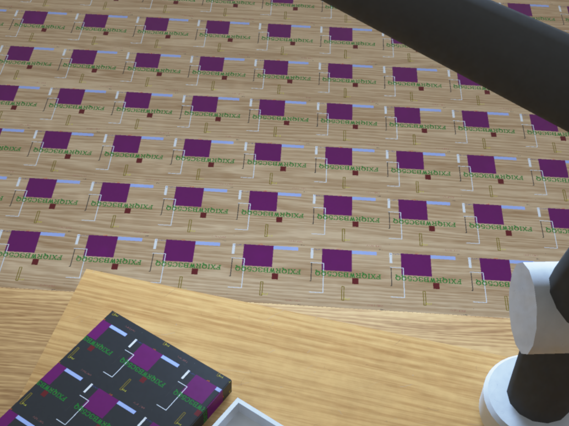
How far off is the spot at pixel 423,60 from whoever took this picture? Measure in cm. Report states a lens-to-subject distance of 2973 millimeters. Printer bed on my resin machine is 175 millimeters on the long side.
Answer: 297.3
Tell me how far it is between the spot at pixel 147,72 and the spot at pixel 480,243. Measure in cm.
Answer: 109.2
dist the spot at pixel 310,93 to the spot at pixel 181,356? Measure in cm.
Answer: 185.5
